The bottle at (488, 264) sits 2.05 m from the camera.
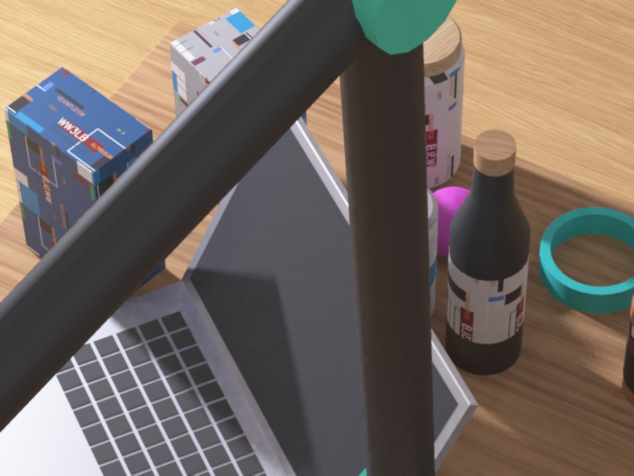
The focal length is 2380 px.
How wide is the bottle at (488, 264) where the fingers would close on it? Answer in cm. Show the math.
Depth = 205.0 cm (as stated)
Endpoints: (449, 250), (529, 254)
Size in the image = sqrt((529 - 449)^2 + (254 - 250)^2) = 80 px
Physical size = depth * size in the image / focal length = 205.0 * 80 / 2380 = 6.9 cm
